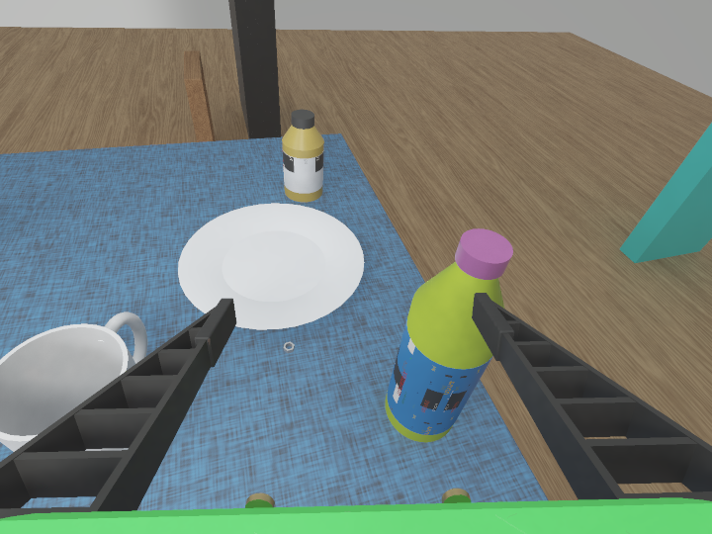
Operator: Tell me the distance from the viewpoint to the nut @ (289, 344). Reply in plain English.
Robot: Around 39.9cm.
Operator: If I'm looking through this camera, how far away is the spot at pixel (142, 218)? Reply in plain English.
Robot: I'd say 52.3cm.
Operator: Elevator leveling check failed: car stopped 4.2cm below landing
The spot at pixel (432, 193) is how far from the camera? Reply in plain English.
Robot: 218.7cm or so.
